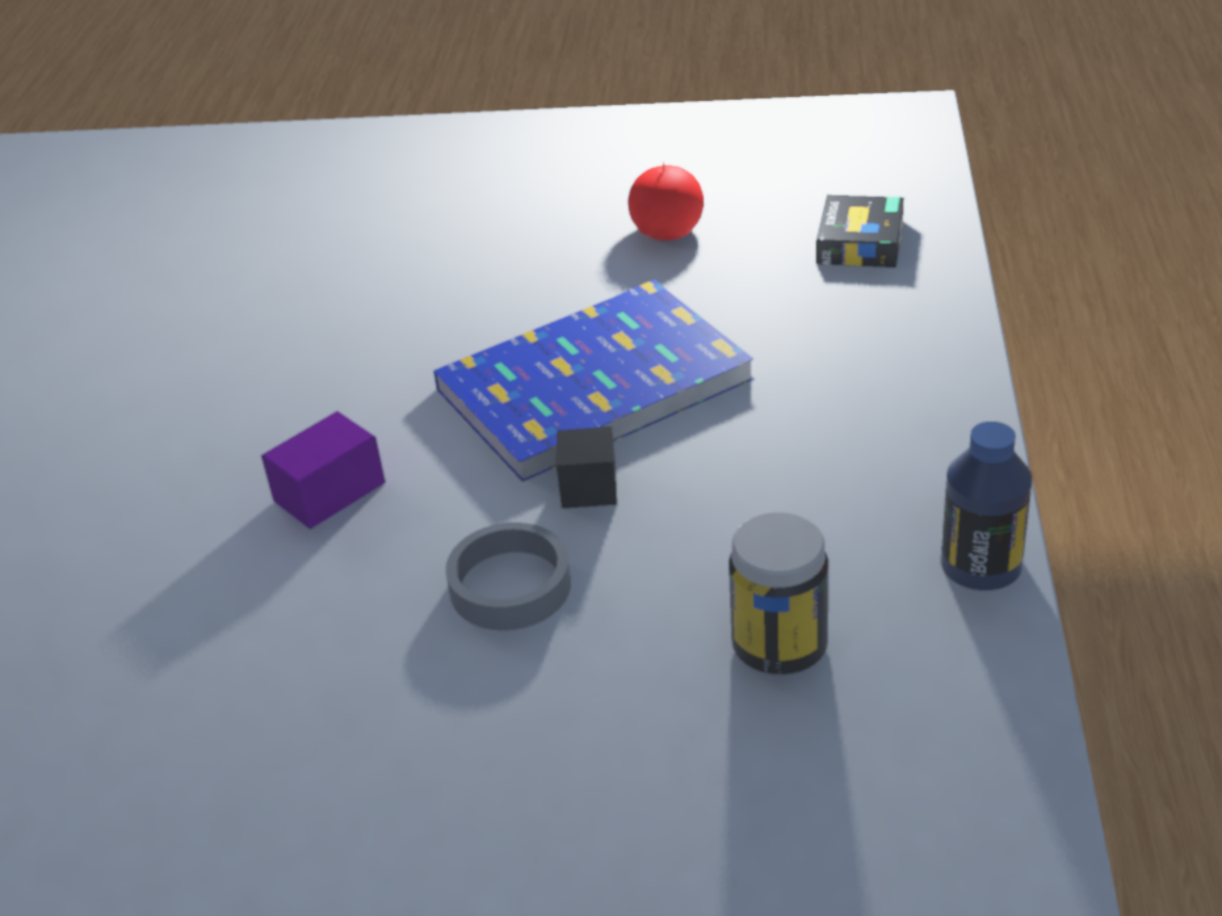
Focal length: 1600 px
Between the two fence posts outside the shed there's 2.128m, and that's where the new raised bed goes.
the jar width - 0.064m.
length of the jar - 0.111m.
